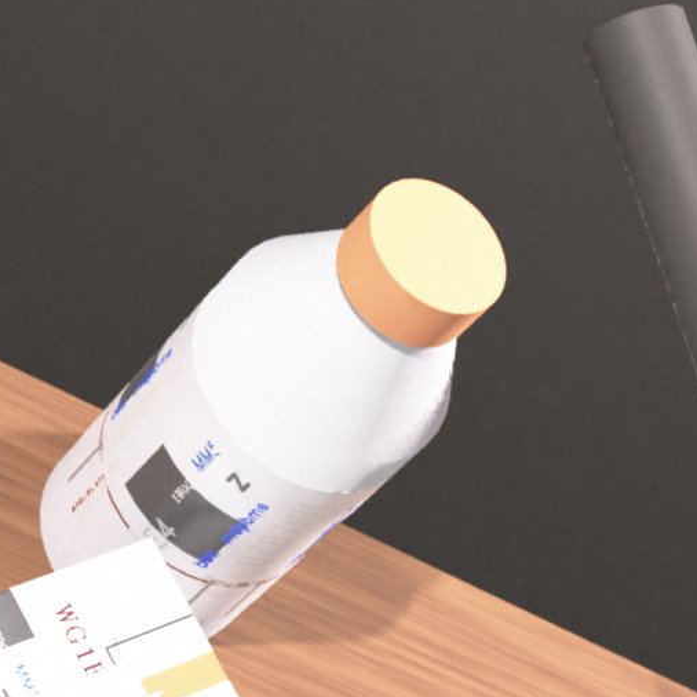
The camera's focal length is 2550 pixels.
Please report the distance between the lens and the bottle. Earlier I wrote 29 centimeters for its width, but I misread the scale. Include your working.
Real size ≈ 5.1 cm
Edge pixels: (187, 319), (375, 491)
Size in the image = √((375 − 187)² + (491 − 319)²) = 255 px
Distance from the camera = focal length × real size ÷ size in the image = 2550 × 5.1 ÷ 255 = 51.0 cm
